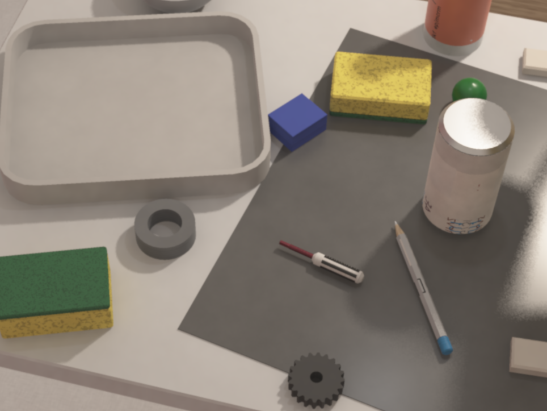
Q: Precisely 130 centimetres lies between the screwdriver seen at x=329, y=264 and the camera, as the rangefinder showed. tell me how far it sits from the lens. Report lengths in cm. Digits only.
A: 130
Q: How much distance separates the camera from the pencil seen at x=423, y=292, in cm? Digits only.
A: 128.2
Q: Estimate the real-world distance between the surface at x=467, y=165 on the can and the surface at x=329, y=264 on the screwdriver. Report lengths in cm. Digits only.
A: 19.4
